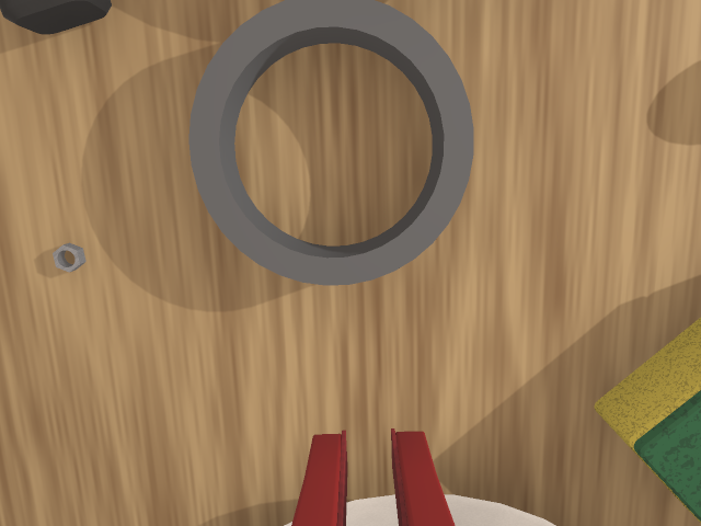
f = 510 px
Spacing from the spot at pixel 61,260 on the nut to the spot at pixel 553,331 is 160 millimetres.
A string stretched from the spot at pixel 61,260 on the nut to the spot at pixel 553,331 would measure 160 millimetres.
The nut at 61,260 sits 159 millimetres from the camera.
